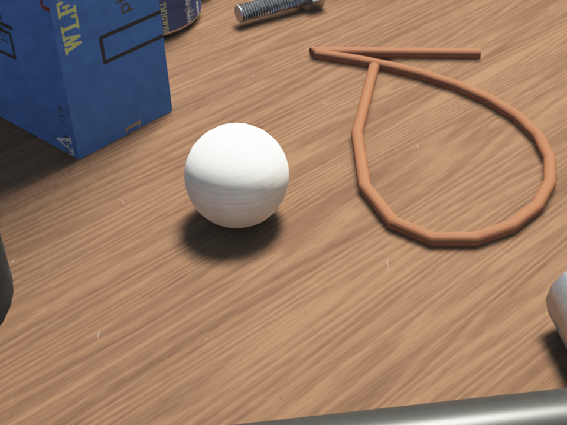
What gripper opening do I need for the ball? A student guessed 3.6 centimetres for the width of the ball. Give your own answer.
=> I'd say 3.9 centimetres.
